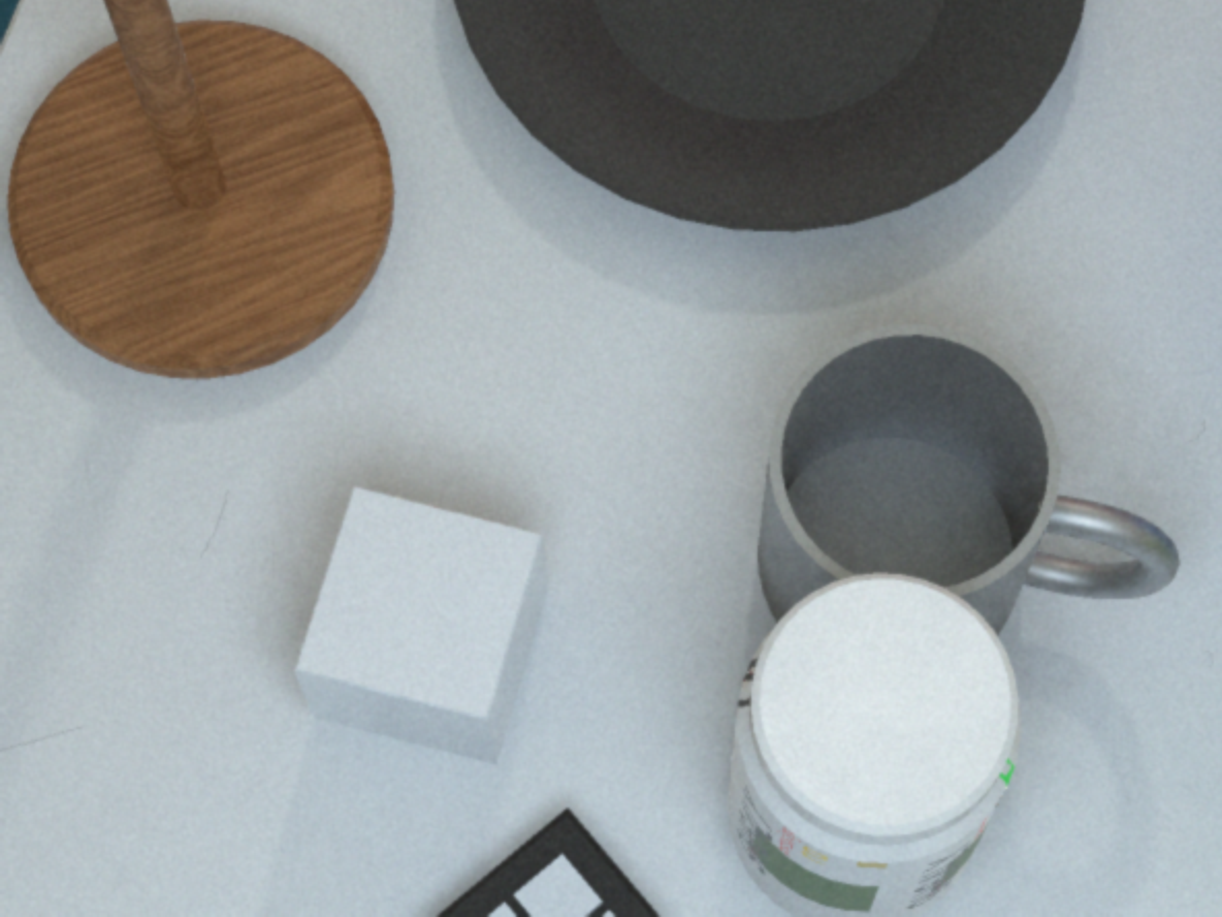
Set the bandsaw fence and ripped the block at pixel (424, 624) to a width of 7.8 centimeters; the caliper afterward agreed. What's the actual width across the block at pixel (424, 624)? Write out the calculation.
Actual size = 7.8 cm (from the question)
There's nothing to calculate: the width is 7.8 cm.
